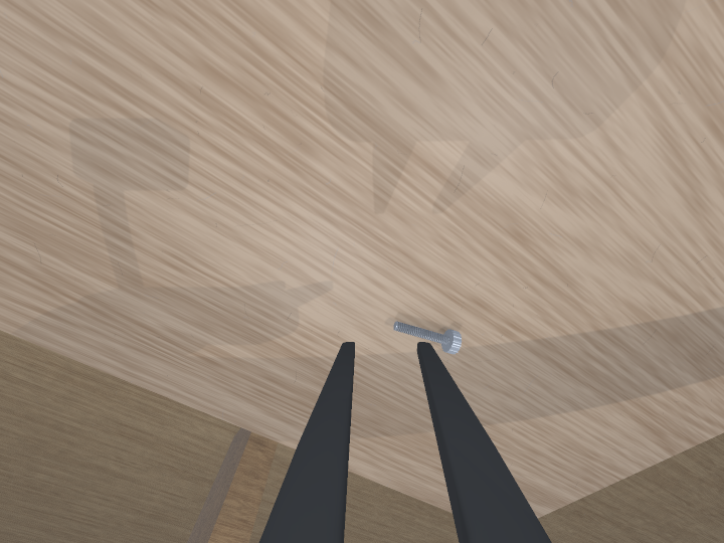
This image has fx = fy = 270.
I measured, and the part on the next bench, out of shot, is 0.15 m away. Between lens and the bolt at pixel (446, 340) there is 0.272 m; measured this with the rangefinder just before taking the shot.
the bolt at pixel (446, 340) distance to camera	0.272 m
